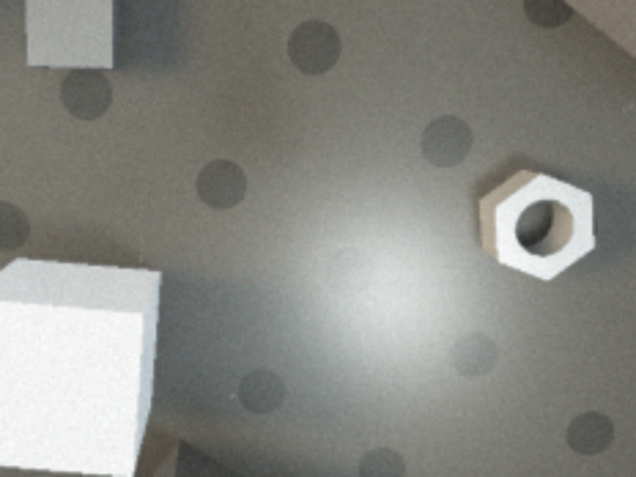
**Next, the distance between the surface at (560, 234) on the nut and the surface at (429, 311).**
Around 0.053 m, point to point.

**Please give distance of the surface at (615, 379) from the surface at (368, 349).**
About 0.095 m apart.

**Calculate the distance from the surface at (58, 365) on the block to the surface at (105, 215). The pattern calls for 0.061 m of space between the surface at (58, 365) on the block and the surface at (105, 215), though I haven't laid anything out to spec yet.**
Just about 0.066 m.

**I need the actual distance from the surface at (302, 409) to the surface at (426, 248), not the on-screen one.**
0.078 m or so.

